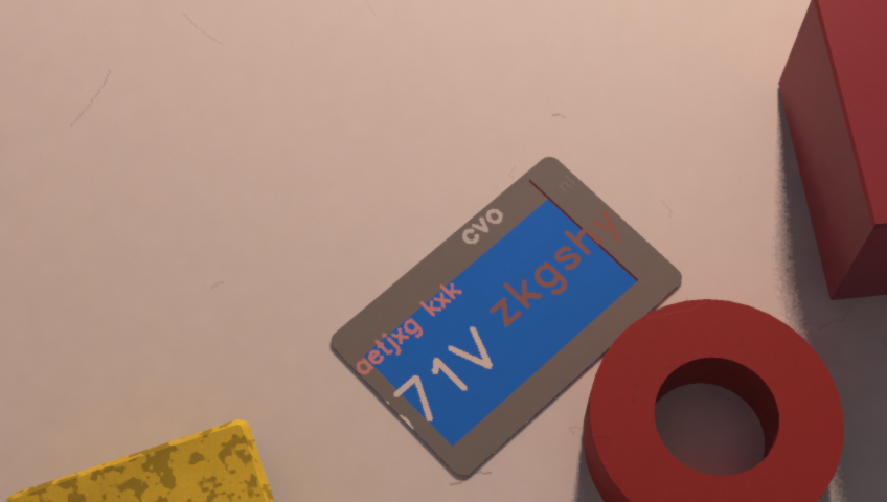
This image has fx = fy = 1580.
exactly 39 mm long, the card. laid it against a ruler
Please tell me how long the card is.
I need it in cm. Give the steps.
Actual span = 3.9 cm (as stated)
There's nothing to calculate: the length is 3.9 cm.
